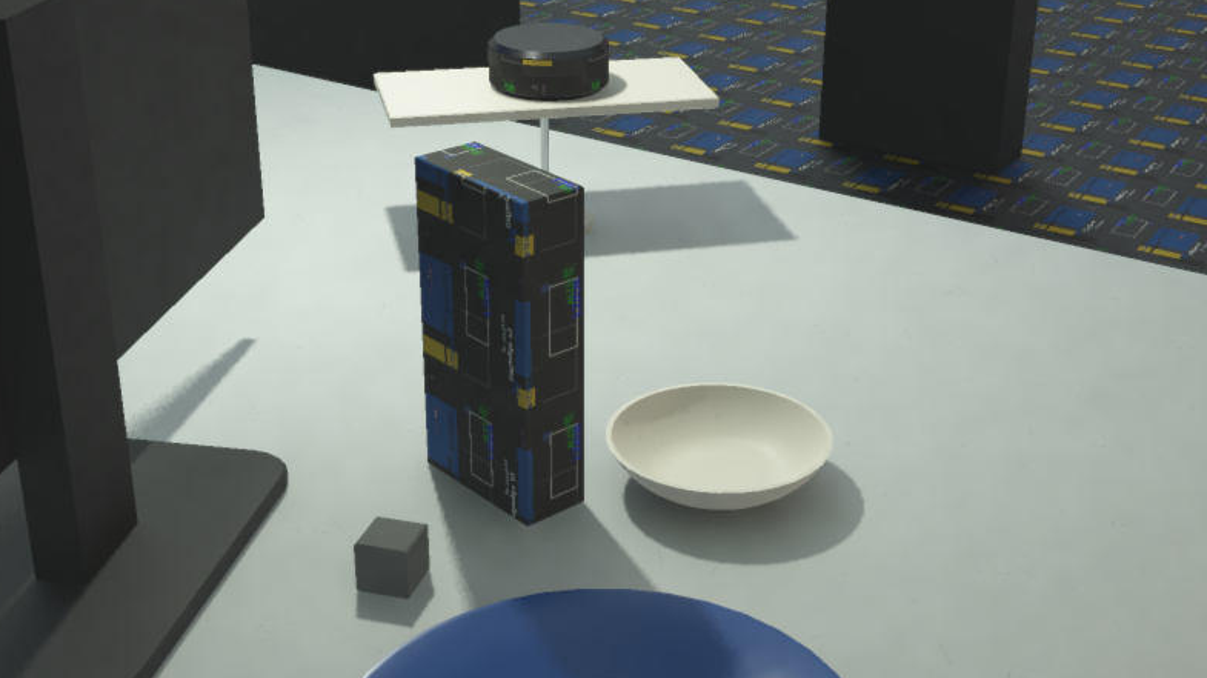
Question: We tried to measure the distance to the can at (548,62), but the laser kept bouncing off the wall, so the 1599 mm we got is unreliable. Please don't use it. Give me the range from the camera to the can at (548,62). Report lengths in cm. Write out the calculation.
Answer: Physical span ≈ 8.2 cm
Edge pixels: (489, 62), (608, 62)
Span in the image = 608 − 489 = 119 px
Focal length ≈ 1670 px
Depth = focal length × physical span / span in the image = 1670 × 8.2 / 119 = 115.1 cm
